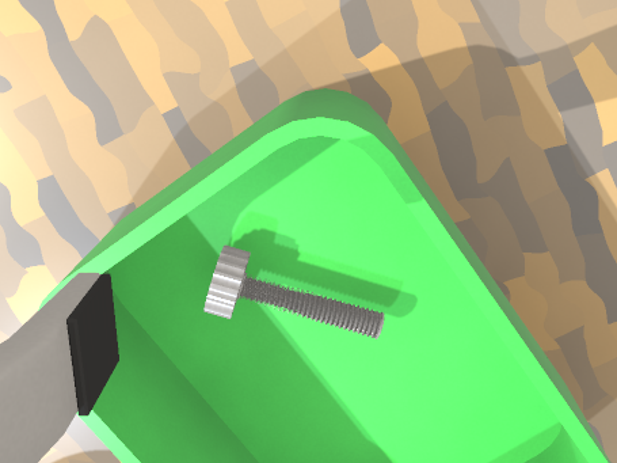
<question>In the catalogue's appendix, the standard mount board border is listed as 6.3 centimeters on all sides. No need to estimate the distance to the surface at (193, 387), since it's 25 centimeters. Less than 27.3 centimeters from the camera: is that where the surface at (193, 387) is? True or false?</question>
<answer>true</answer>
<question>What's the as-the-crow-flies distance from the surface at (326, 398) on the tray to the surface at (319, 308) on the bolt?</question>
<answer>4.2 centimeters</answer>
